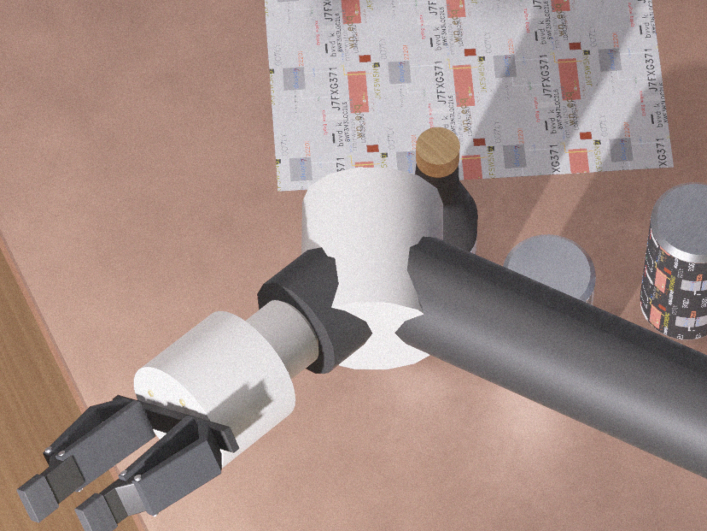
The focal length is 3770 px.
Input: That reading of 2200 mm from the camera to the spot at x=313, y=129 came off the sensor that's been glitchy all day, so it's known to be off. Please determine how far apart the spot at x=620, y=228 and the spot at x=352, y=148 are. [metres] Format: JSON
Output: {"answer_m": 0.21}
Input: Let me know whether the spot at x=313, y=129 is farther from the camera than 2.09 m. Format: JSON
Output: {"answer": true}
